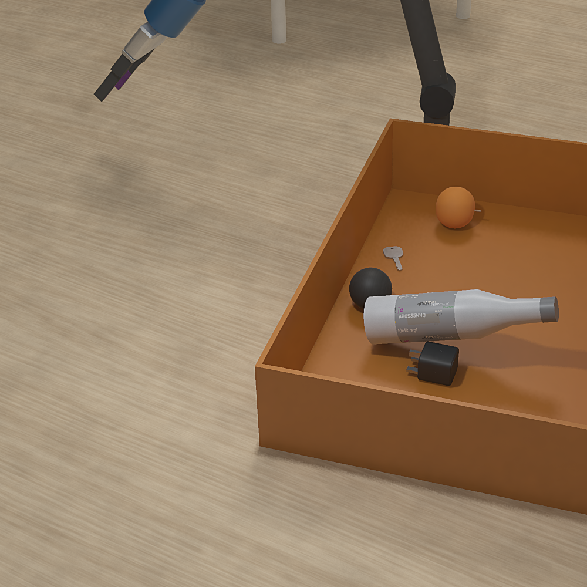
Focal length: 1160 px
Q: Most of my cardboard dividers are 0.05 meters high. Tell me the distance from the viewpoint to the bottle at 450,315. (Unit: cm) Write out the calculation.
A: Physical size ≈ 5.8 cm
Endpoints: (459, 291), (462, 339)
Size in the image = √((462 − 459)² + (339 − 291)²) = 48 px
Distance from the camera = focal length × physical size / size in the image = 1160 × 5.8 / 48 = 140.2 cm
